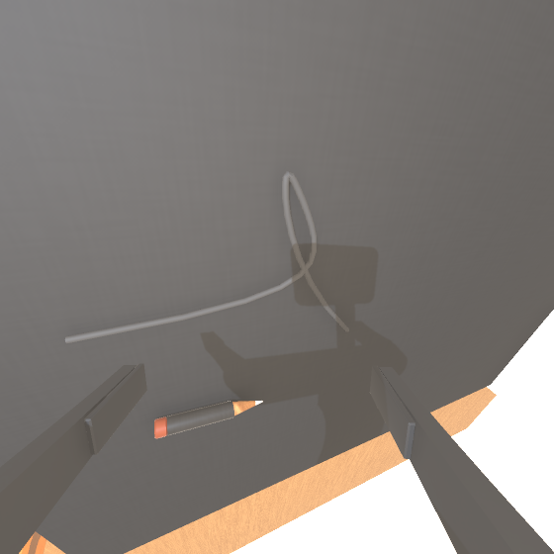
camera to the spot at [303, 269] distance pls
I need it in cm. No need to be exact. 19
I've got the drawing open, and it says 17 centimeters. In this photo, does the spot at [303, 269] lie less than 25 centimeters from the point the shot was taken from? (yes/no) Yes.
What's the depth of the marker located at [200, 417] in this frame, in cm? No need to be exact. 20
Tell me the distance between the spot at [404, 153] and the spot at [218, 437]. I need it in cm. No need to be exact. 28
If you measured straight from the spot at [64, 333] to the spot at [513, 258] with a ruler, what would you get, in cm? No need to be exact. 41
